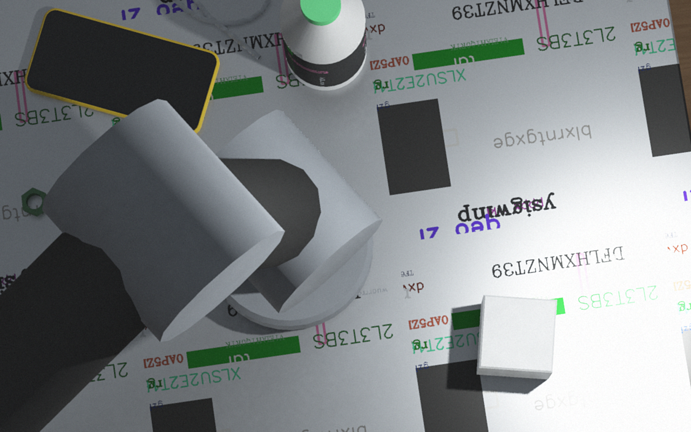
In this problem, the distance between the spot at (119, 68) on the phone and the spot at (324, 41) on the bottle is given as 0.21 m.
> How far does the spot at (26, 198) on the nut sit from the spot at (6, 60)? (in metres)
0.12
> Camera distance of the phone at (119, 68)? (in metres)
2.12
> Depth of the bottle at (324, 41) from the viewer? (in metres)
1.99
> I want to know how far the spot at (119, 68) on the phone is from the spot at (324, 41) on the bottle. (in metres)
0.21
